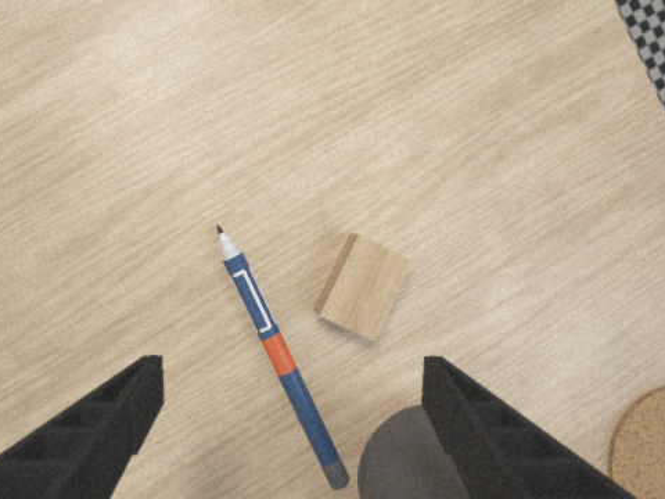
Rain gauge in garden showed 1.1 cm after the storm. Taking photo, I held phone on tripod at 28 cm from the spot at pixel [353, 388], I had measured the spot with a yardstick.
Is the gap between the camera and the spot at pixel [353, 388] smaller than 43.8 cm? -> Yes
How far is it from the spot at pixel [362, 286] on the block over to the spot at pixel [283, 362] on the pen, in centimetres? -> 5.4 cm
